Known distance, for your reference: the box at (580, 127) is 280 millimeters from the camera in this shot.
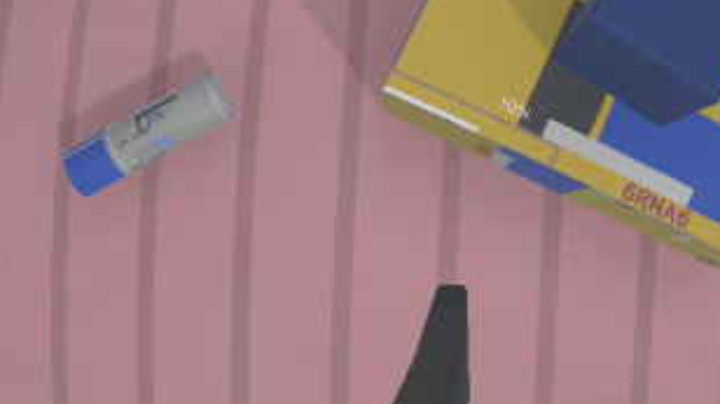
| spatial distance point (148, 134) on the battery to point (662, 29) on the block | 229 millimeters |
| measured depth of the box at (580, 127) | 280 millimeters |
